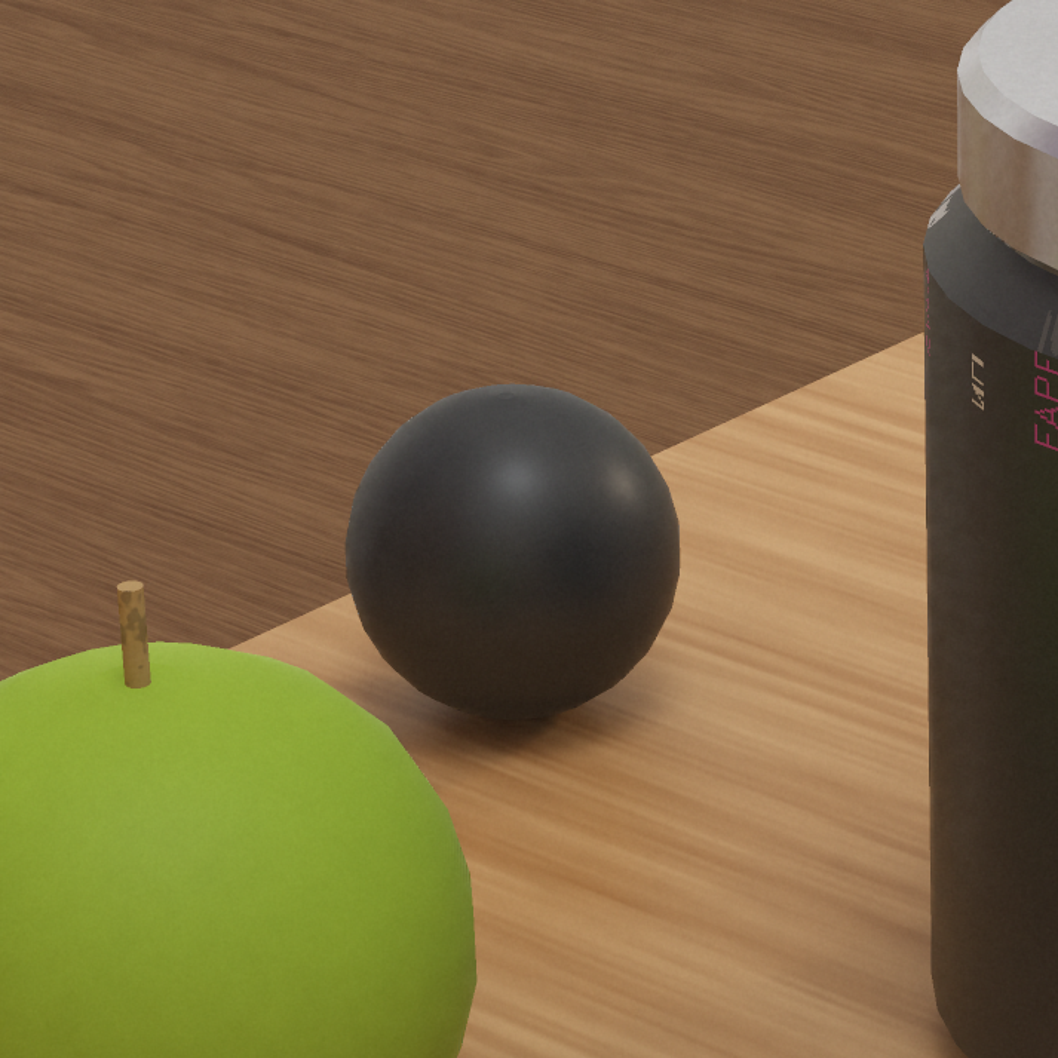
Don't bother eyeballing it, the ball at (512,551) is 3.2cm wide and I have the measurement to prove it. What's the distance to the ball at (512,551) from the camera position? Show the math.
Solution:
Real size ≈ 3.2 cm, as given
Edge pixels: (346, 552), (678, 552)
Apparent size = 678 - 346 = 332 px
Focal length ≈ 5110 px
Distance from the camera = focal length · real size / apparent size = 5110 · 3.2 / 332 = 49.3 cm
